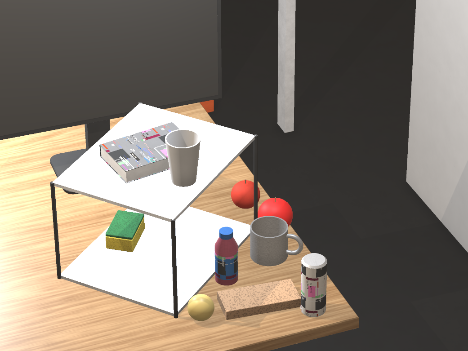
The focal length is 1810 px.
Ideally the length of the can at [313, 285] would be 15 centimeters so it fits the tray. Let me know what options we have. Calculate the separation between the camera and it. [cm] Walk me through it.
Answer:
True span ≈ 14.0 cm
Edges: (313, 317), (314, 253)
Span in the image = √((314 − 313)² + (317 − 253)²) = 64 px
Depth = focal length × true span / span in the image = 1810 × 14.0 / 64 = 395.9 cm
